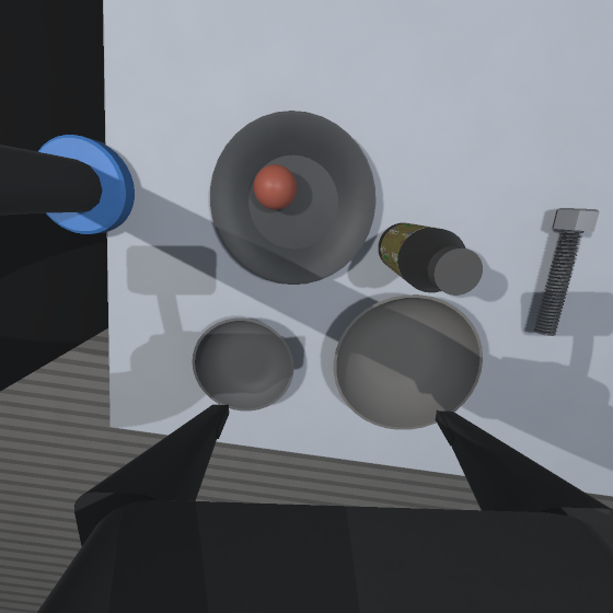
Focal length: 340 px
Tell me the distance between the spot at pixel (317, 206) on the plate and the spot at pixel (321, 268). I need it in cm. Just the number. 6.2
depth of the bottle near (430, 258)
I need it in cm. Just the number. 22.9
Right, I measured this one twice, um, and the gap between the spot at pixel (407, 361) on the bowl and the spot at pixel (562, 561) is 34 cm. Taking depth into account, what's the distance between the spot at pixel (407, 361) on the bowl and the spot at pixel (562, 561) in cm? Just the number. 34
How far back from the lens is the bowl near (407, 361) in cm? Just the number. 40.2
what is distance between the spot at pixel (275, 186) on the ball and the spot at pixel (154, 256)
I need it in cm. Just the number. 16.3
